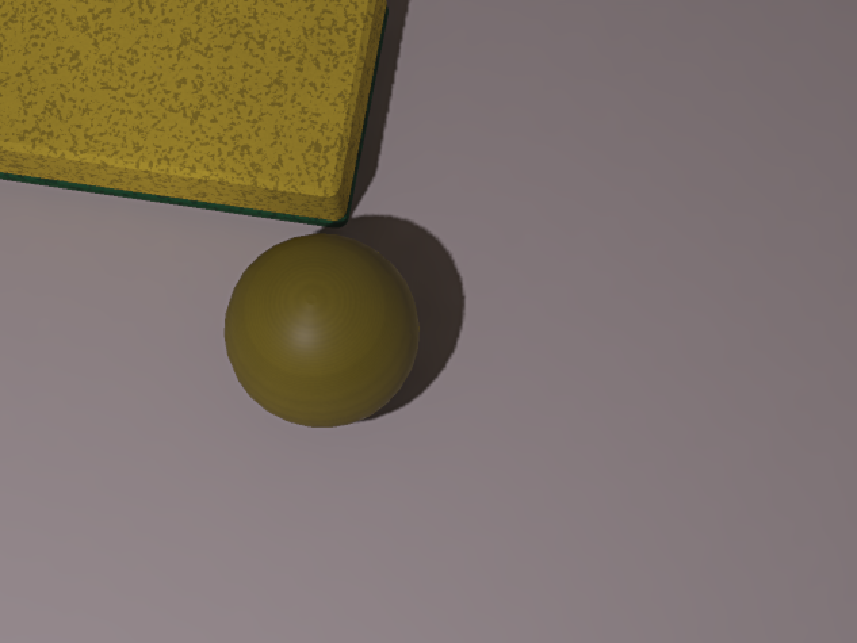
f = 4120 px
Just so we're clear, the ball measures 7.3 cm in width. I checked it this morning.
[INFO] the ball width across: 7.3 cm
